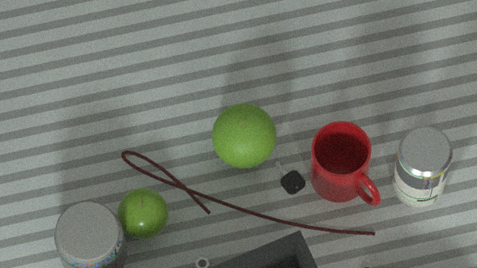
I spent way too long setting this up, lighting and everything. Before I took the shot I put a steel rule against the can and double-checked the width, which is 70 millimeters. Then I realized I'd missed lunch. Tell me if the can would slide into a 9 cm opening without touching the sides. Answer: yes
